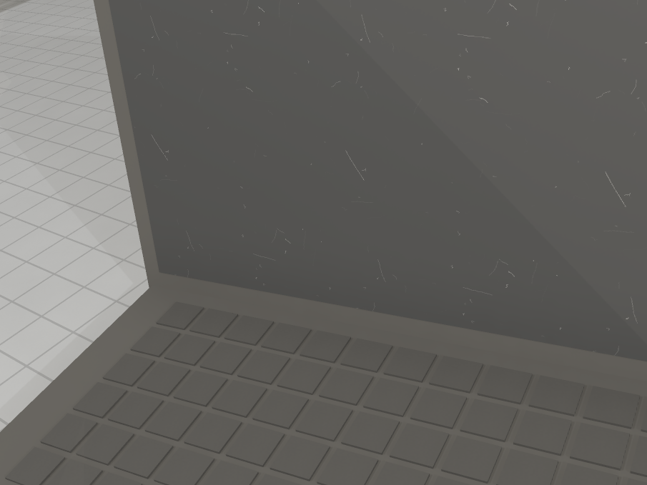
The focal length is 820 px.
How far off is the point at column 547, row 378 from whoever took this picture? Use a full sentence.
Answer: Seen from the camera, the point at column 547, row 378 lies at a depth of 30.5 centimeters.
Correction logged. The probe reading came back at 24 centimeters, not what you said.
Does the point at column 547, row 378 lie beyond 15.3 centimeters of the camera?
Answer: yes
